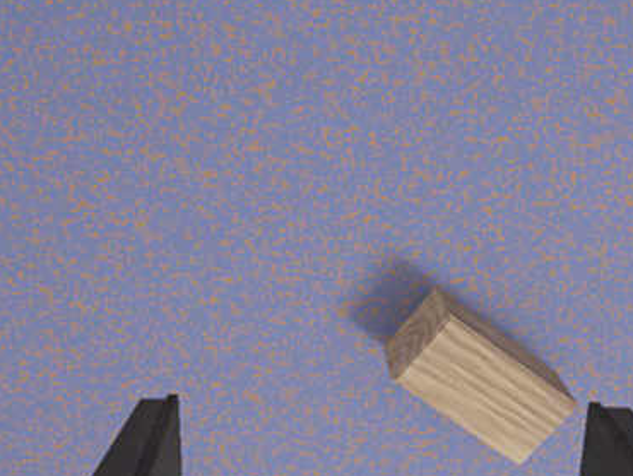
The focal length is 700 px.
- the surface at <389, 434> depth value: 279 millimetres
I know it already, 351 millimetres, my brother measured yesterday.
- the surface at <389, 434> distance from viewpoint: 351 millimetres
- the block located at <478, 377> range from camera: 306 millimetres
